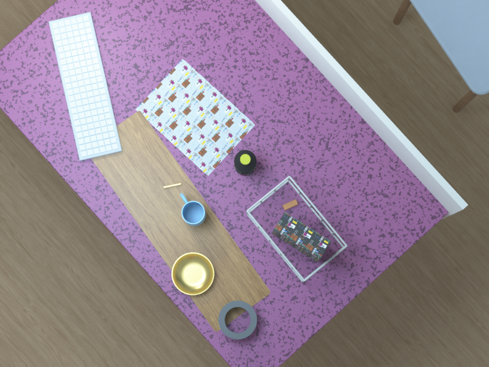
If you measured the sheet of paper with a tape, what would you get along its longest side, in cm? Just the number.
30
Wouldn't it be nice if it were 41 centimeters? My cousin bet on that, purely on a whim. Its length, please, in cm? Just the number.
30
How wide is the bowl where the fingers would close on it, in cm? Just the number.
12
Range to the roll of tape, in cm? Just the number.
394
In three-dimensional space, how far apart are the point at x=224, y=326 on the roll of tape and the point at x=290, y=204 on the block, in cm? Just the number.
41
